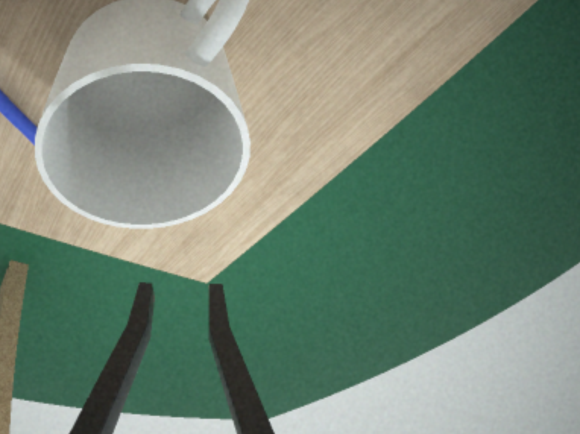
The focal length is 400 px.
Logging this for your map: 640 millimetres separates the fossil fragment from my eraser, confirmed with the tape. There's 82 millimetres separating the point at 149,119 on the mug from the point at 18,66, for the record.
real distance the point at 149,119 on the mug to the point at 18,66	82 millimetres
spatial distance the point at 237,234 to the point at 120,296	1993 millimetres
